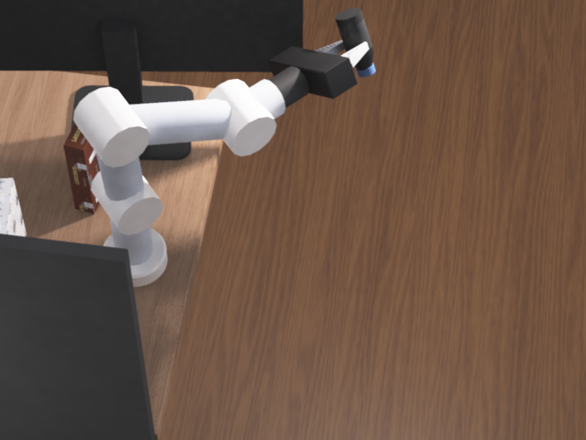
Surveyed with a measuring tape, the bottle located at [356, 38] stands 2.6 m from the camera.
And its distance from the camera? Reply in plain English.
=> It's 2.6 m away.
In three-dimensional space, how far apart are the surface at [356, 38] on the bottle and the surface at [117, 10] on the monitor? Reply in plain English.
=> It comes to 0.41 m.
